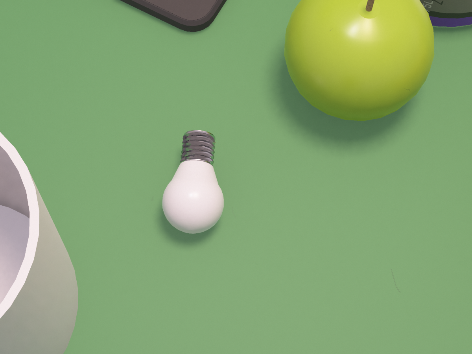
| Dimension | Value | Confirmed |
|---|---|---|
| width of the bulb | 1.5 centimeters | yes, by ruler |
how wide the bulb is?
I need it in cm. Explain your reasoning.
Real size ≈ 1.5 cm (from the question)
There's nothing to calculate: the width is 1.5 cm.
